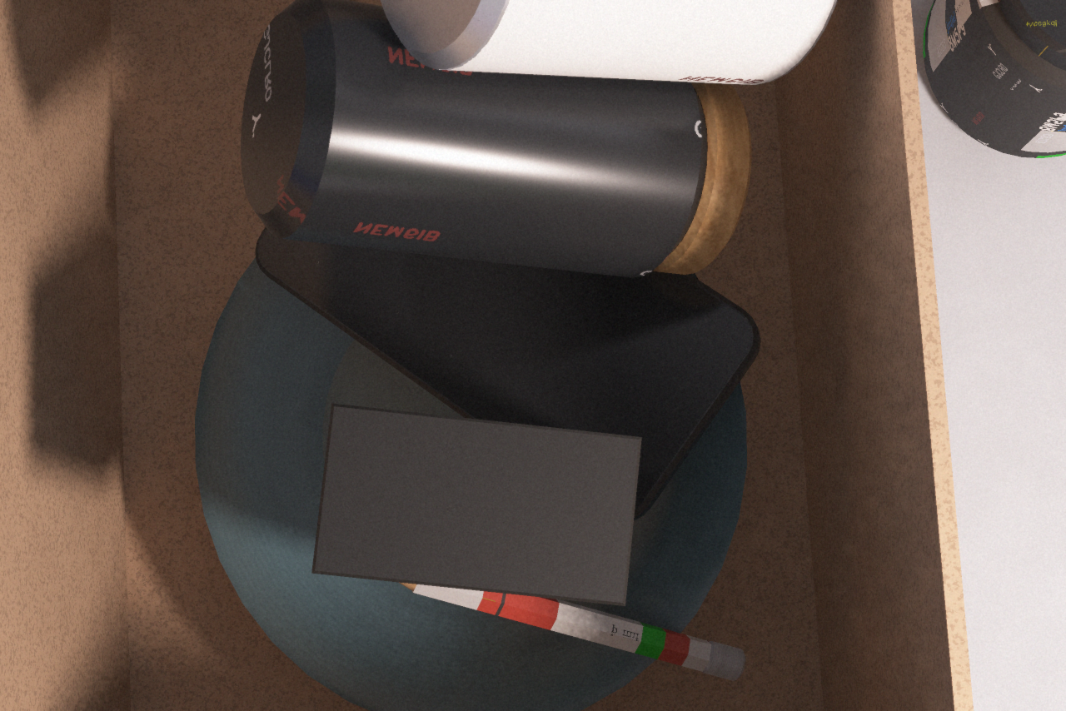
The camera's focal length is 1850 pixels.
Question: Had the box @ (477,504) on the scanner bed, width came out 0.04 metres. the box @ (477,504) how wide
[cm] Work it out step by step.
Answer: Physical size ≈ 4.0 cm, as given
There's nothing to calculate: the width is 4.0 cm.
